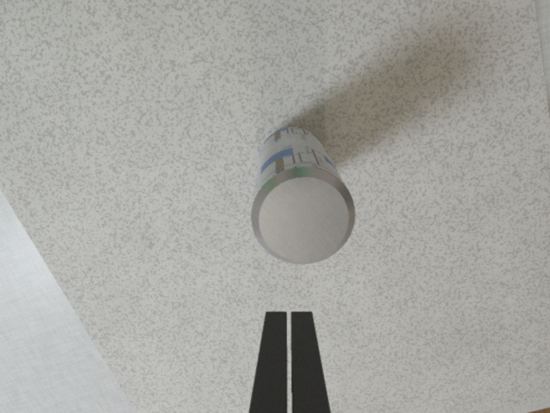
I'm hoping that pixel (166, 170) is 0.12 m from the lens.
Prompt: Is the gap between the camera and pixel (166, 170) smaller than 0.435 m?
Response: yes

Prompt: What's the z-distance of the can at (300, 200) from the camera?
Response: 0.202 m

